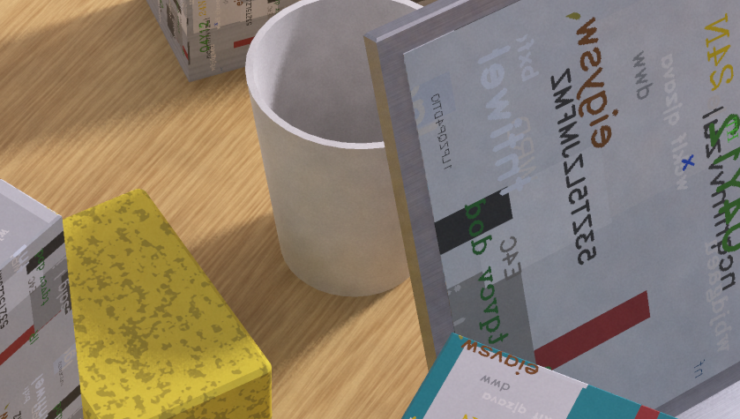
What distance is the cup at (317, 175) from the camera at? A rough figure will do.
91cm or so.
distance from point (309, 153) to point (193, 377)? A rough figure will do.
Around 9cm.
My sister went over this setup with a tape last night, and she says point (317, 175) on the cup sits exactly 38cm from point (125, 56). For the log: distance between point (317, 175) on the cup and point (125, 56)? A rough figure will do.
Based on your figure, 38cm.
